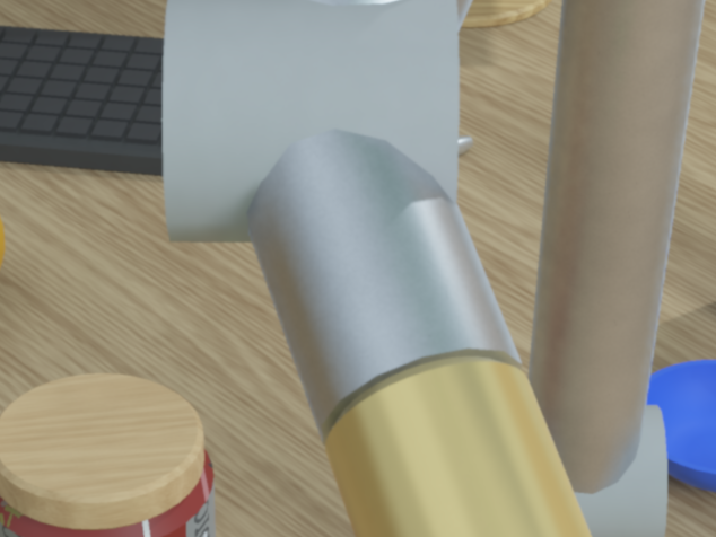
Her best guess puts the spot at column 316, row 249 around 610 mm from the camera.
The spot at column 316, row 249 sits 472 mm from the camera.
